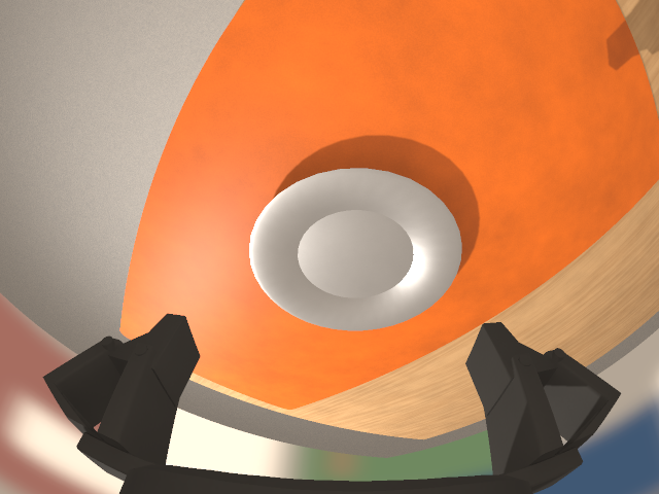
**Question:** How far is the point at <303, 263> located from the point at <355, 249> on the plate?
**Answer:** ~4.1 cm

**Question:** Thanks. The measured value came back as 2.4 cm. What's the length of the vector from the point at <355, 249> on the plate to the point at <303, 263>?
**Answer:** 2.4 cm

